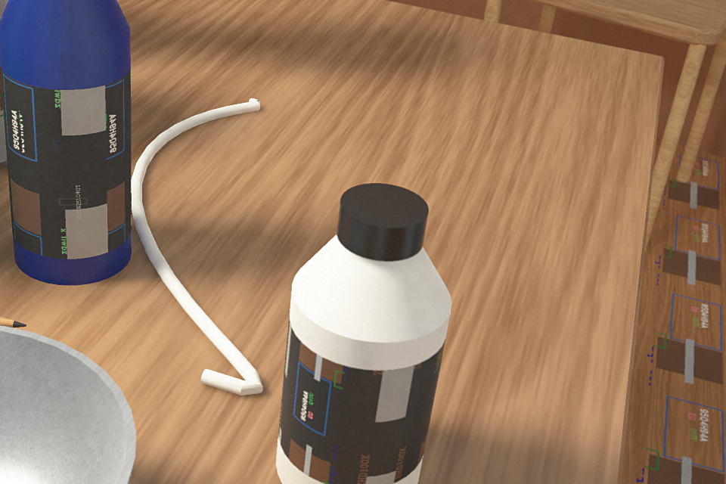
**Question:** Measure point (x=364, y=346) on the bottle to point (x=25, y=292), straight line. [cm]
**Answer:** around 20.9cm

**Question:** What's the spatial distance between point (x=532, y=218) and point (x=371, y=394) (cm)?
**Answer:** around 26.7cm

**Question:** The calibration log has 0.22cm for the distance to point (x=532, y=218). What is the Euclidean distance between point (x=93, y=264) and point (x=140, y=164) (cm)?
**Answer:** around 11cm

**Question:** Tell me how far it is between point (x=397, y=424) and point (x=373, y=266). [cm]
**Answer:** around 6.1cm

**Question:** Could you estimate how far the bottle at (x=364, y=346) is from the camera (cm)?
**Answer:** around 35.1cm

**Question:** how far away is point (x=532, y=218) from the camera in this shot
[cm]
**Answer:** About 60.3cm, going by the photo. Is 0.22cm a typo?

